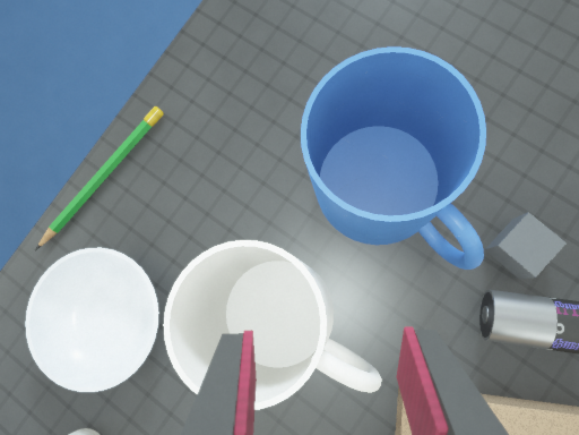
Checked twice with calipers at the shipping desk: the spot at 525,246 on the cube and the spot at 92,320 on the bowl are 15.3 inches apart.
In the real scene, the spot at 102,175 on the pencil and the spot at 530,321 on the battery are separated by 15.8 inches, point to point.
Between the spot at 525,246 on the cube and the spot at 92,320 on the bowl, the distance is 15.3 inches.
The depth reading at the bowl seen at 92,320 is 17.3 inches.
